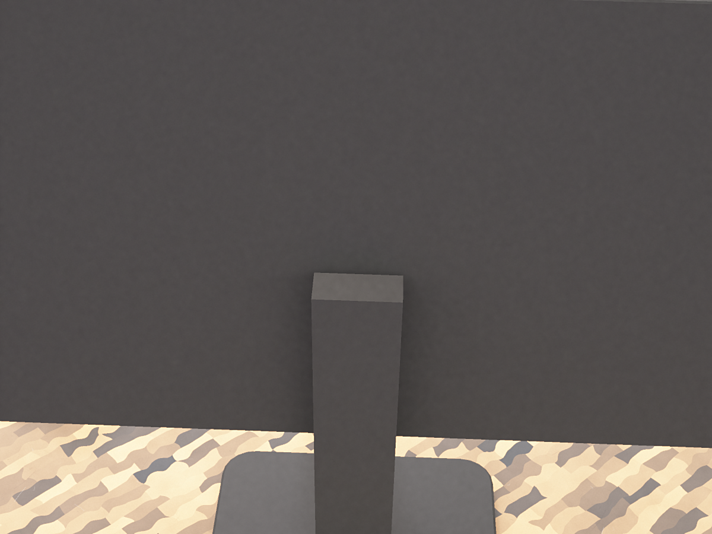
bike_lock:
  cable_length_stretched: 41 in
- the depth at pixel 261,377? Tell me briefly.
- Around 30.2 in.
